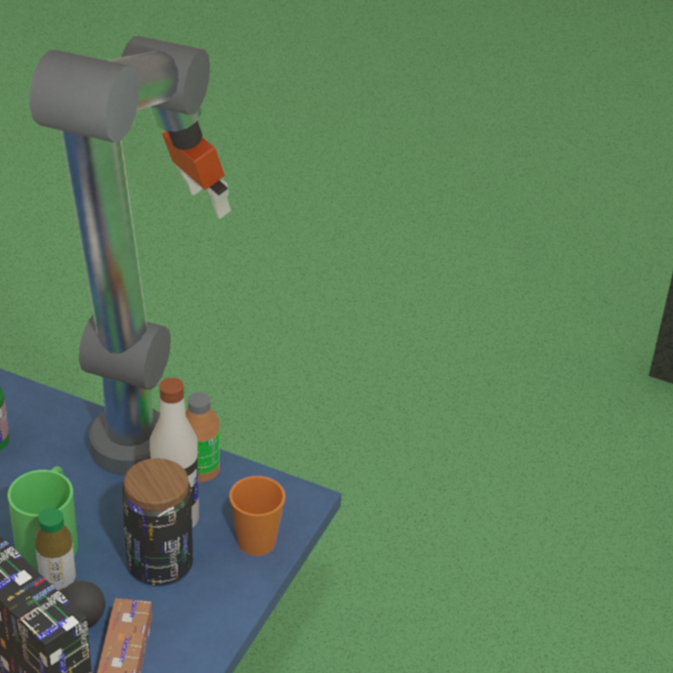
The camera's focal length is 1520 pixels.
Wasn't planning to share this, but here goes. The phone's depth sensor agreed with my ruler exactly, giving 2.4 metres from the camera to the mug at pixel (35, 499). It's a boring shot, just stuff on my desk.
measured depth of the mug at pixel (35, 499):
2.4 metres
